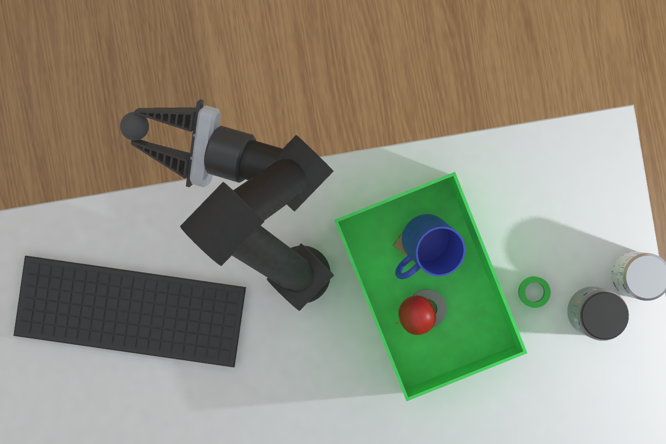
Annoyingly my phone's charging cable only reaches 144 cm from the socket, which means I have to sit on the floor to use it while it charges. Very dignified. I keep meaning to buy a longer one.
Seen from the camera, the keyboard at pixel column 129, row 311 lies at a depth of 249 cm.
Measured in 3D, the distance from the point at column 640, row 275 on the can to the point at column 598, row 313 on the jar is 9 cm.
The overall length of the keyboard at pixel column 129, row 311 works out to 36 cm.
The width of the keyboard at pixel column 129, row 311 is 13 cm.
